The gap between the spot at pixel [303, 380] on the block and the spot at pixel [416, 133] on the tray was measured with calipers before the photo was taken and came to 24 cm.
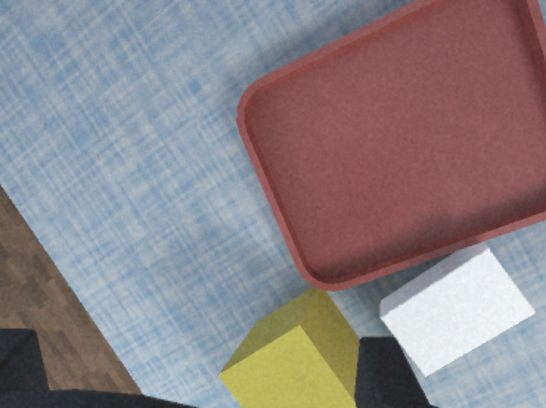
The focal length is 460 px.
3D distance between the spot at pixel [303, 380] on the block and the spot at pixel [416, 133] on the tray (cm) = 24
